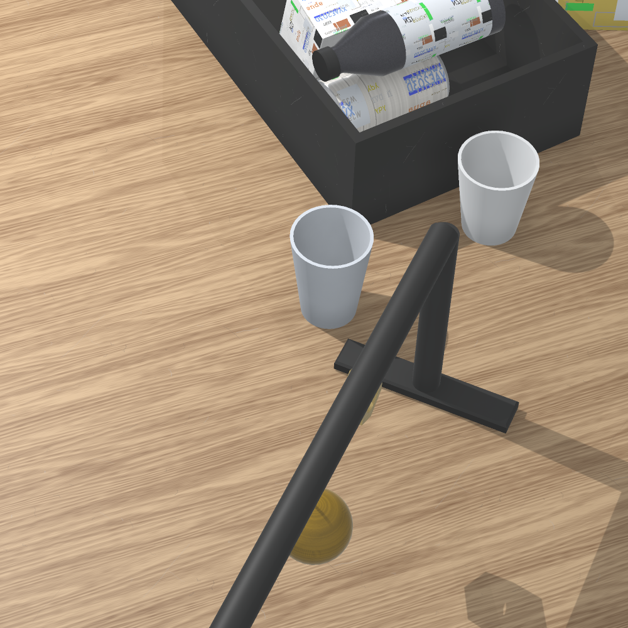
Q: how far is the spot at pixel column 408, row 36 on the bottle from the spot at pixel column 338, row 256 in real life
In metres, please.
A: 0.22 m
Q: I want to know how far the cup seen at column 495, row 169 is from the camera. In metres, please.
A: 1.64 m
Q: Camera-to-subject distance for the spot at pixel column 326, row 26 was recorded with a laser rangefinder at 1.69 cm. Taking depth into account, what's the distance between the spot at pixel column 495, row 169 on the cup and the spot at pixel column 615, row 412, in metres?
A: 0.26 m
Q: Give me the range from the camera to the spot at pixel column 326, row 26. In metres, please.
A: That 1.69 cm doesn't fit this picture. I'd estimate 1.69 m.
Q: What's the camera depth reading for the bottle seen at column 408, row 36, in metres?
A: 1.64 m
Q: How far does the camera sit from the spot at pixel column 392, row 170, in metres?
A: 1.61 m
